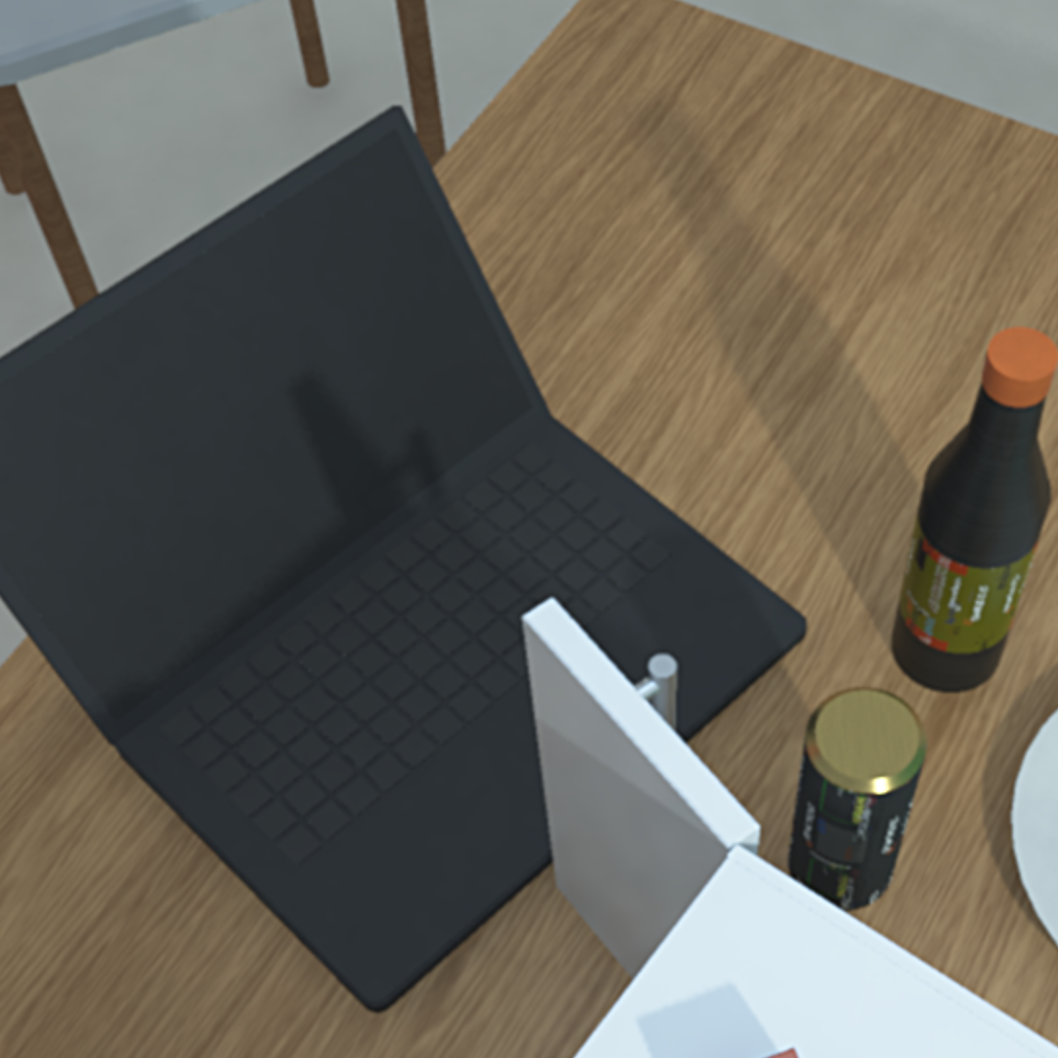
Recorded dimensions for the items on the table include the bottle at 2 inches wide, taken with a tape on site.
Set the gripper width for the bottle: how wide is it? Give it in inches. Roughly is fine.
2 inches.
